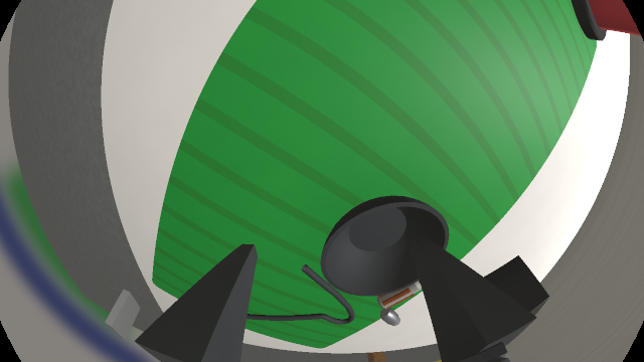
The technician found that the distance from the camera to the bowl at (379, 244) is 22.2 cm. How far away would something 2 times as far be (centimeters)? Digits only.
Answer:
44.4
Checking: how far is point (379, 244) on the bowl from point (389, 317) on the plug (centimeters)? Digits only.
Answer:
15.5
